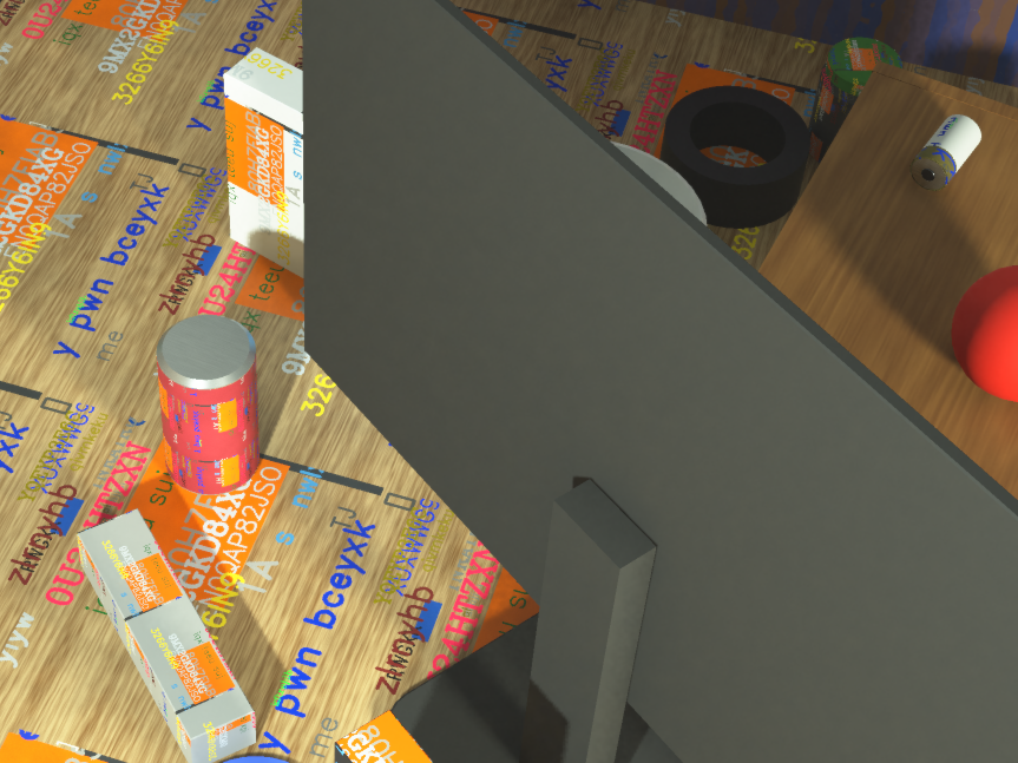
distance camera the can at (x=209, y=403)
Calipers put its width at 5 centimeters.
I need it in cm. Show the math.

Real size = 5.0 cm (your figure)
Endpoints: (160, 407), (257, 401)
Apparent size = √((257 - 160)² + (407 - 401)²) = 97 px
Focal length ≈ 2140 px
Distance = focal length × real size / apparent size = 2140 × 5.0 / 97 = 110.3 cm
